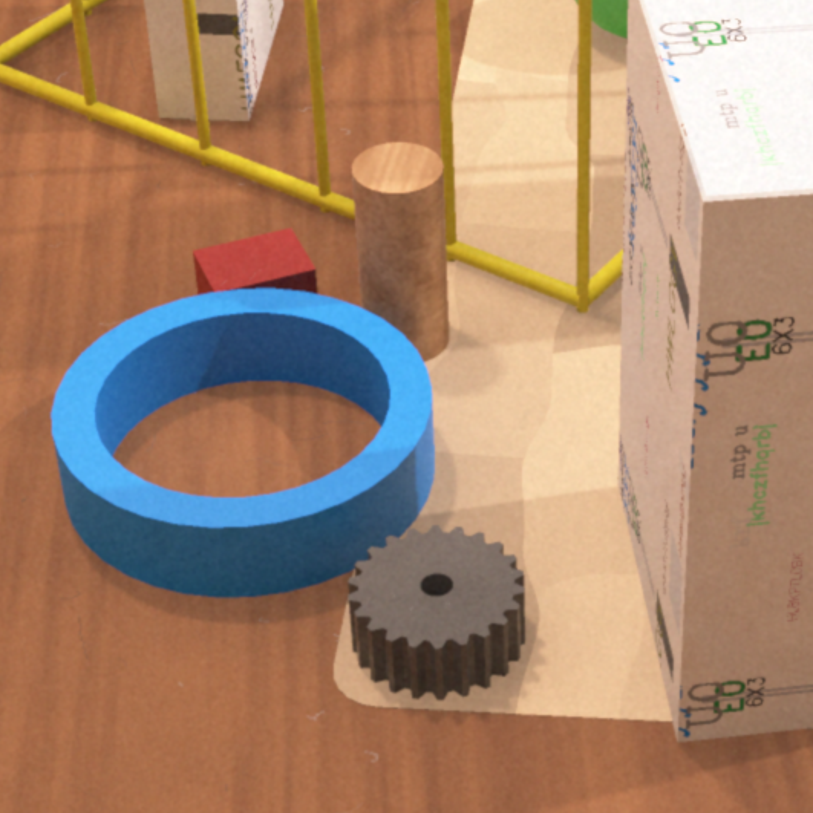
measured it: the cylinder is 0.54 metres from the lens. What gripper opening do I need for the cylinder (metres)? 0.021 metres
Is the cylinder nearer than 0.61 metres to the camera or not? yes
